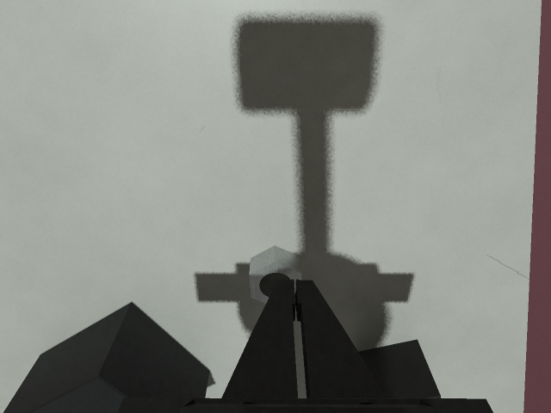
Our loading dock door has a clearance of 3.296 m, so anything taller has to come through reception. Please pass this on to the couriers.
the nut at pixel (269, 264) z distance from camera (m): 0.185
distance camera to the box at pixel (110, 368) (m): 0.18
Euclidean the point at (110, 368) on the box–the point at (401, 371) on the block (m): 0.153
